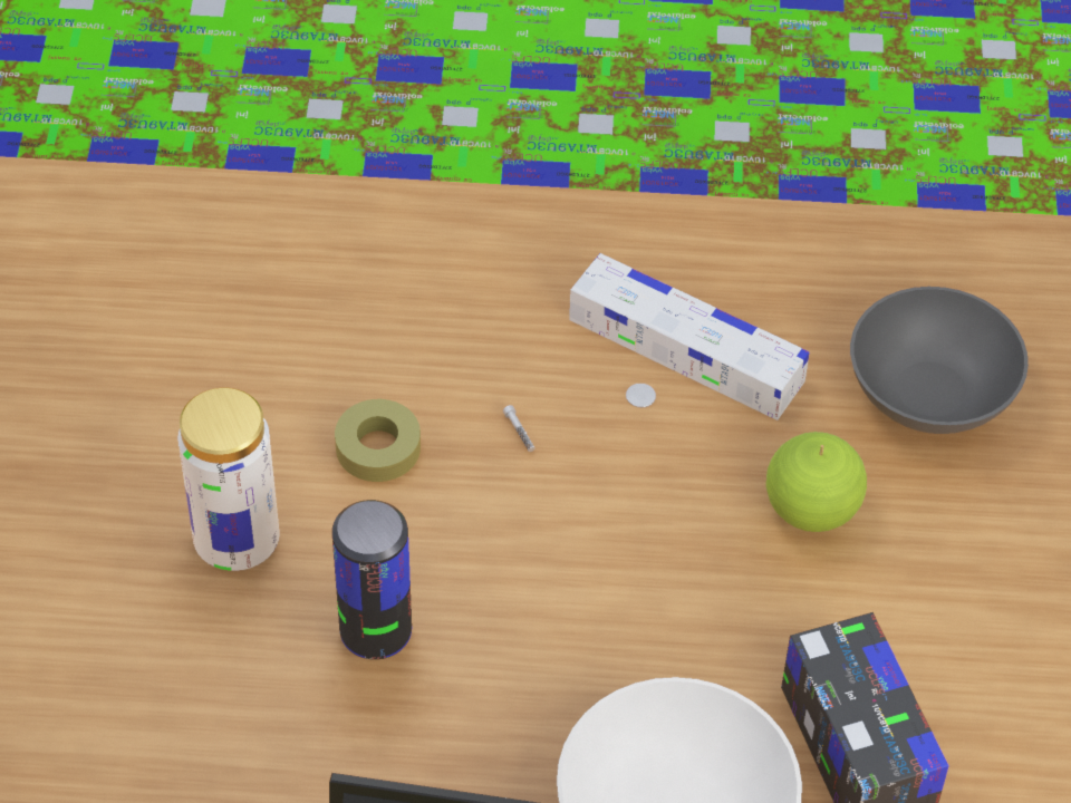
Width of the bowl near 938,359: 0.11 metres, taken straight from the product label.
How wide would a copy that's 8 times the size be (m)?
0.88 metres
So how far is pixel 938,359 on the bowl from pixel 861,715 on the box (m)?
0.31 metres
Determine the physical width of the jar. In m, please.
0.05 metres
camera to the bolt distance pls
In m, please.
1.68 metres
